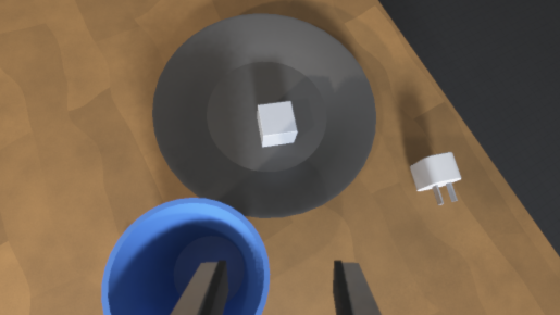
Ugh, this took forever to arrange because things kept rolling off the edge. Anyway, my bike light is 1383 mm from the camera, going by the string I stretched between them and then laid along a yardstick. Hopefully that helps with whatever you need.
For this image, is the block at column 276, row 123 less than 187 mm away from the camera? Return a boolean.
false
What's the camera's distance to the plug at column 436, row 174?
The depth is 264 mm.
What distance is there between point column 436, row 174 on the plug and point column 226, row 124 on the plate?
Just about 182 mm.
